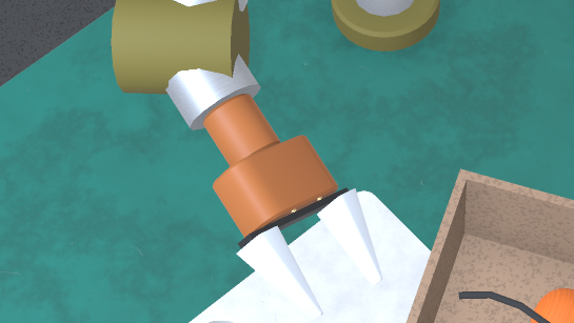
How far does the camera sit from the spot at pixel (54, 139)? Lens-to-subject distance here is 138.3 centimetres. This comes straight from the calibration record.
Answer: 138.3 centimetres
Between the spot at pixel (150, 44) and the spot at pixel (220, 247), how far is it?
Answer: 29.3 centimetres
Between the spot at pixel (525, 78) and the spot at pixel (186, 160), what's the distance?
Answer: 37.9 centimetres
